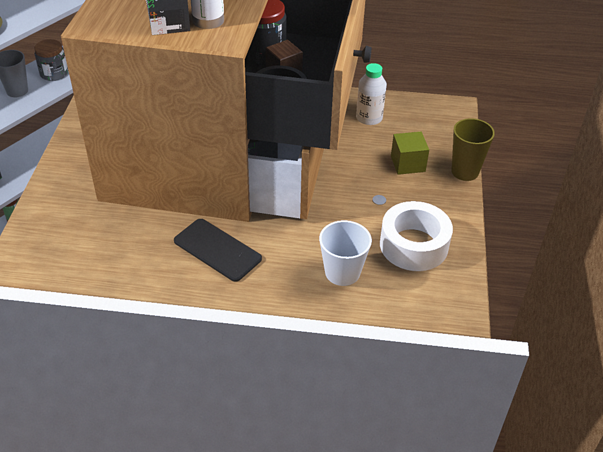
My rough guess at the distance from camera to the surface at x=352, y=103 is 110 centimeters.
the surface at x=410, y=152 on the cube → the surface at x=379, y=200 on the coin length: 10 centimeters.
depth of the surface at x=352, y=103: 164 centimeters.
